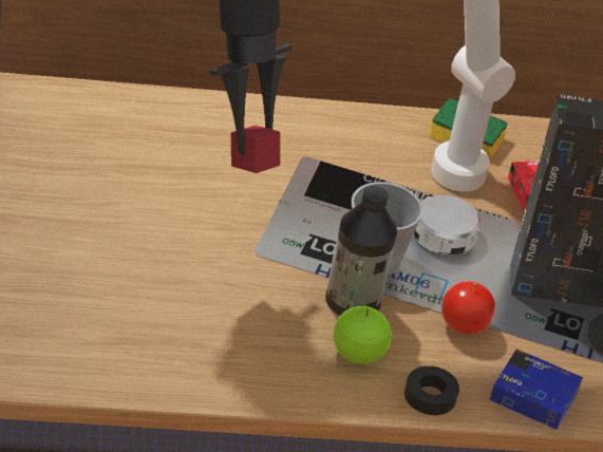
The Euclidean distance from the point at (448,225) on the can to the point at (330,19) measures 0.48 meters.
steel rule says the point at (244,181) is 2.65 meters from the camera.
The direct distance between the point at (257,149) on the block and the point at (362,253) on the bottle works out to 0.17 meters.
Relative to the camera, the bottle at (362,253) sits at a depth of 2.42 meters.
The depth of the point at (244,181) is 2.65 meters.
